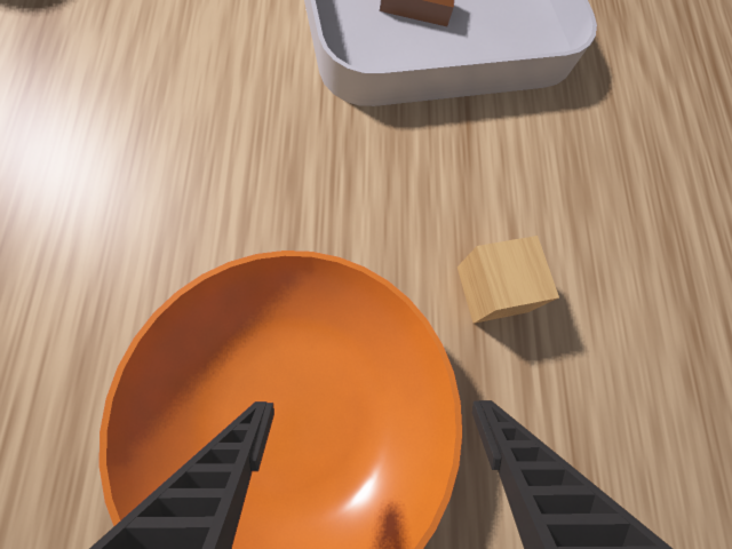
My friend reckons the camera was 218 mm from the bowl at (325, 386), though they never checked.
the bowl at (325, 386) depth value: 228 mm.
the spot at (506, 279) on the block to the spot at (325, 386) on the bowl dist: 111 mm.
